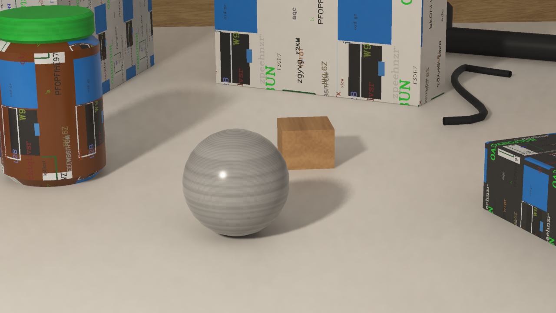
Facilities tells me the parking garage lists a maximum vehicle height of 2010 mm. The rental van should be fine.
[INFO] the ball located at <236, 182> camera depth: 578 mm
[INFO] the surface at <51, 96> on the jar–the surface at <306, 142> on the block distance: 164 mm
